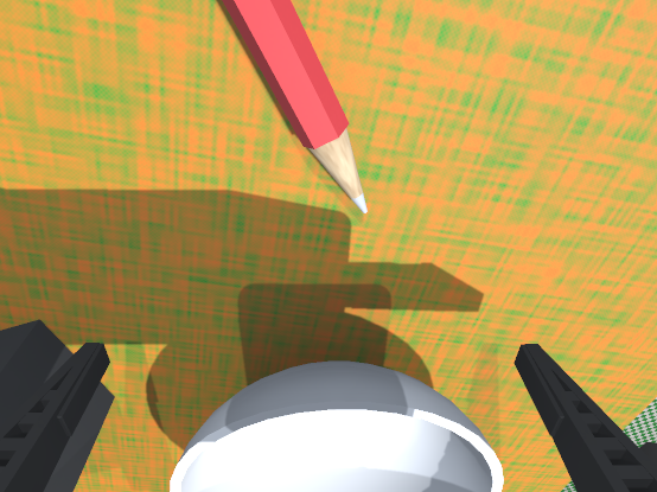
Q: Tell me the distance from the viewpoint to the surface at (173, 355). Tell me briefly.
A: The camera is 133 millimeters from the surface at (173, 355).
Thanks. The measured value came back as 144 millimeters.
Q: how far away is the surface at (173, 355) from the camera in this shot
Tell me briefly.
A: 144 millimeters.
